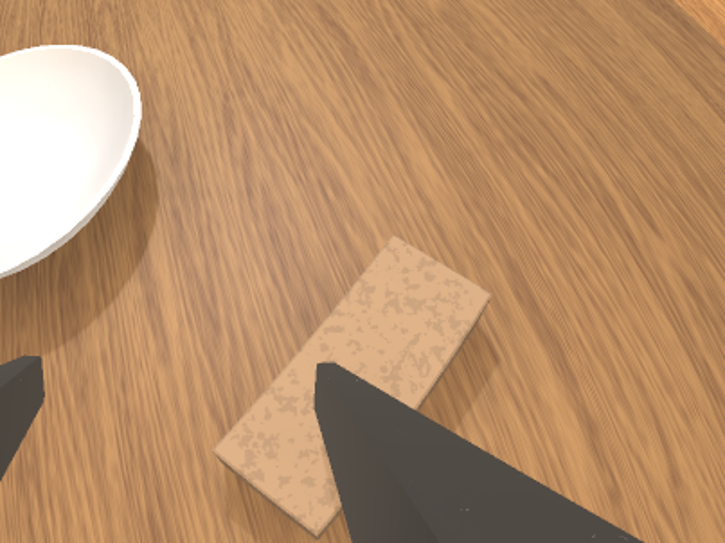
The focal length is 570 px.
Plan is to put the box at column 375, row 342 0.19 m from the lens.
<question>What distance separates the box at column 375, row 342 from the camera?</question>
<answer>The box at column 375, row 342 sits about 0.179 m away.</answer>
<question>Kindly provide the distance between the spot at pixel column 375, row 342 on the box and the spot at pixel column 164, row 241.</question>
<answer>Straight line: 0.1 m.</answer>
